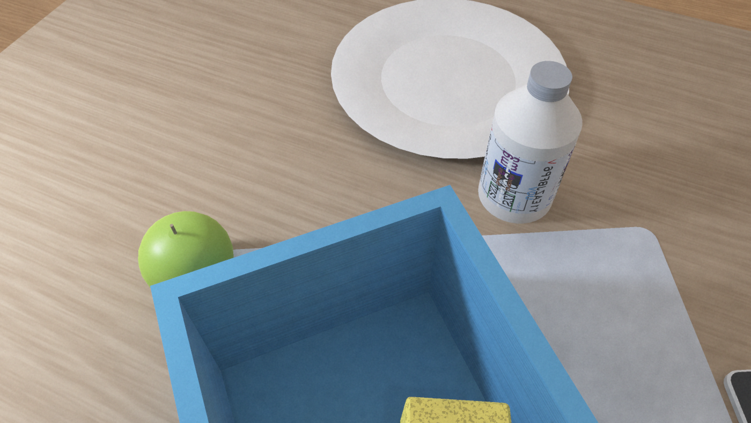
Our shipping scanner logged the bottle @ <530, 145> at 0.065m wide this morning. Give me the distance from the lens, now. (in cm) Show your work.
Real size = 6.5 cm (from the question)
Opposite edges: (491, 126), (570, 156)
Size in the image = sqrt((570 - 491)^2 + (156 - 126)^2) = 85 px
Focal length: about 600 px
Depth = focal length * real size / size in the image = 600 * 6.5 / 85 = 45.9 cm
